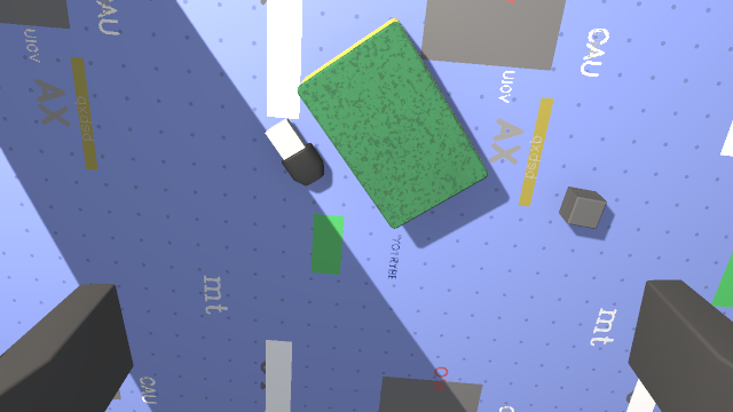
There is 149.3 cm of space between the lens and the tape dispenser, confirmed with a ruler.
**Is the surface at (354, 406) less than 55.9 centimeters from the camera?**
yes

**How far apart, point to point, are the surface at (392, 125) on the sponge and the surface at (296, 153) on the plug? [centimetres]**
5.7 centimeters

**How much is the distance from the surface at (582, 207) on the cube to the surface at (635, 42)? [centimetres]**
8.6 centimeters

